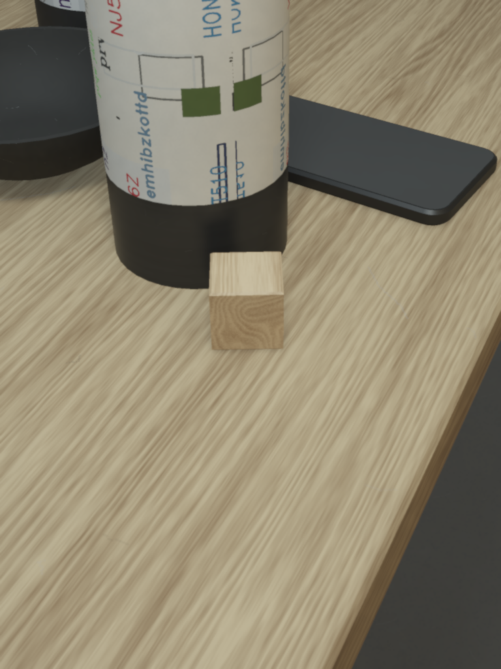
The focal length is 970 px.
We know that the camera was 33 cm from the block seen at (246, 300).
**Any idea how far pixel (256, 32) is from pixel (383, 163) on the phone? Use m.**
0.129

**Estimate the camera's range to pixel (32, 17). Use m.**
0.597

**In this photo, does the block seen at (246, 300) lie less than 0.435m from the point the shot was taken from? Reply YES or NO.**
YES

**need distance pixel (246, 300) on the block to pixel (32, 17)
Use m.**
0.35

